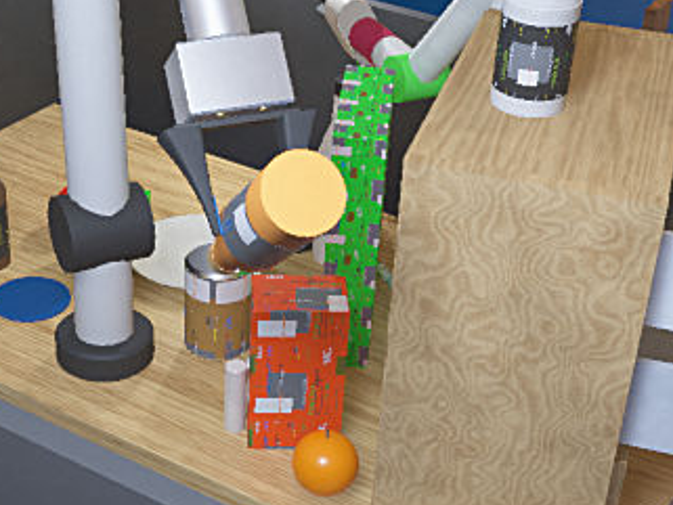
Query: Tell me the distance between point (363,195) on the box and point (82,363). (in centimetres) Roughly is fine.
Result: 34 cm
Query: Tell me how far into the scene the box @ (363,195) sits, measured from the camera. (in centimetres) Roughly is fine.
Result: 139 cm
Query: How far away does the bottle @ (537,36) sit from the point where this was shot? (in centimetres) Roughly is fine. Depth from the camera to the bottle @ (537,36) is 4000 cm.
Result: 4000 cm can't be right. It looks like about 114 cm.
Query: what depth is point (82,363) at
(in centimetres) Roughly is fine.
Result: 143 cm
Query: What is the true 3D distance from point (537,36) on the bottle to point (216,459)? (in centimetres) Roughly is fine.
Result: 52 cm
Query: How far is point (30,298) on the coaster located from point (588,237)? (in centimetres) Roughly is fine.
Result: 74 cm
